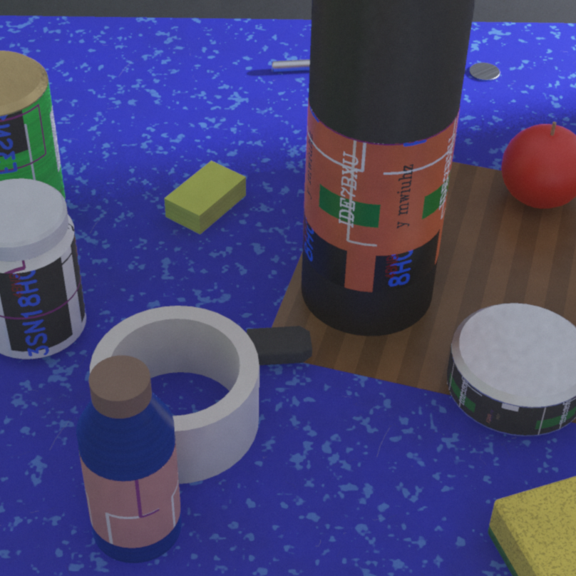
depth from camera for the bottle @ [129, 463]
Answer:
~59.9 cm
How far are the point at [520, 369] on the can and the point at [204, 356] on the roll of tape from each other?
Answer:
~19 cm
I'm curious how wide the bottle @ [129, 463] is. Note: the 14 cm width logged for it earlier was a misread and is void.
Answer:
~4.8 cm
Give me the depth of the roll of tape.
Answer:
~74.4 cm
